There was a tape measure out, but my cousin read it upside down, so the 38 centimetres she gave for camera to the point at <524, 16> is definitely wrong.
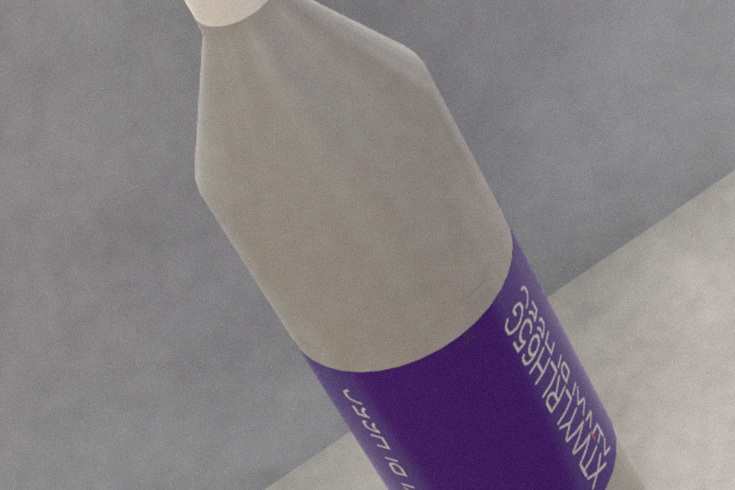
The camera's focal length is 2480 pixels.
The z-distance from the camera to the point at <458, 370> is 87 centimetres.
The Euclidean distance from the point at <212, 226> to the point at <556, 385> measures 16 centimetres.
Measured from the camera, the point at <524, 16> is 100 centimetres away.
